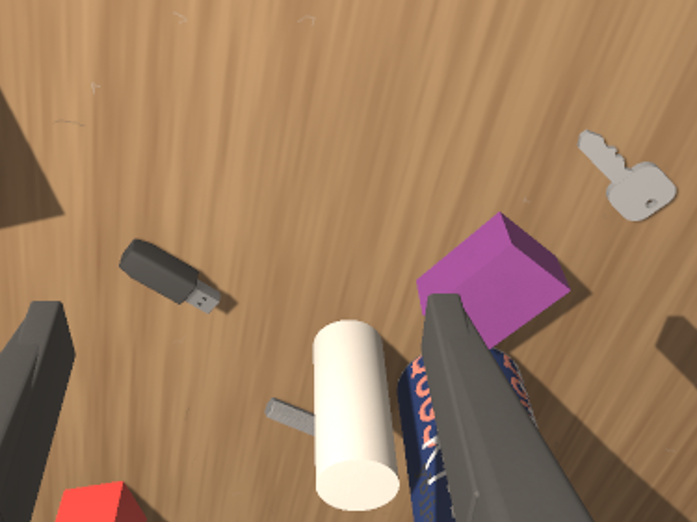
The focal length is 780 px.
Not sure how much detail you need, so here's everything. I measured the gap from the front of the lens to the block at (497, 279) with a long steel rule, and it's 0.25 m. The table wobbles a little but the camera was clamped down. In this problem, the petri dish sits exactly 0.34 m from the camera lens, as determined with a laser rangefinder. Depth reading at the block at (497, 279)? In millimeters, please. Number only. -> 250
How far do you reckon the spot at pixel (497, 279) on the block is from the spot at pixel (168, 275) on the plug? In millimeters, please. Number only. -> 105
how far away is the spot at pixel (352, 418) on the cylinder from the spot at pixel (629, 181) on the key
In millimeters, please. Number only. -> 112
